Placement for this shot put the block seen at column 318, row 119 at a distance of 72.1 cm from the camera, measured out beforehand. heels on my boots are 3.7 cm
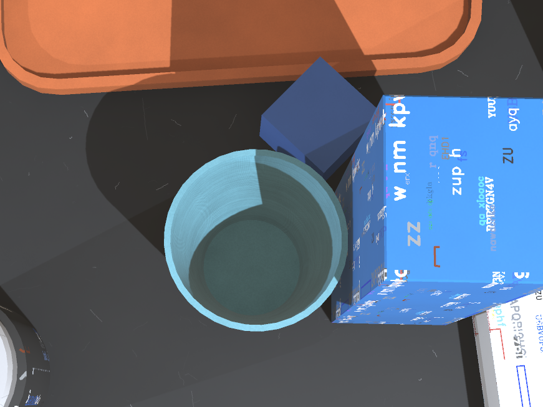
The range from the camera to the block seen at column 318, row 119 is 72.1 cm.
